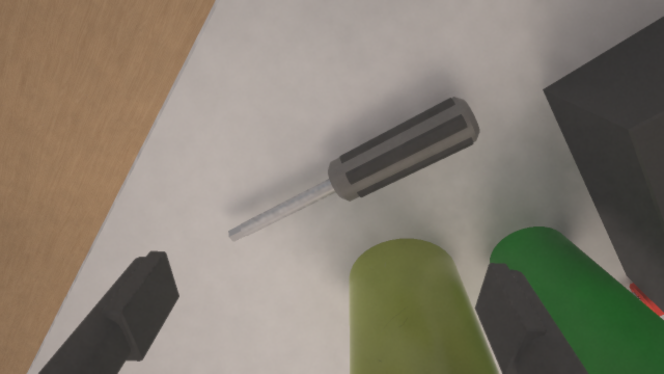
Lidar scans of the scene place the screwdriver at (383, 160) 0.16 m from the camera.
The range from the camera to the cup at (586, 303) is 0.149 m.
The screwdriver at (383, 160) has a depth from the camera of 0.16 m.
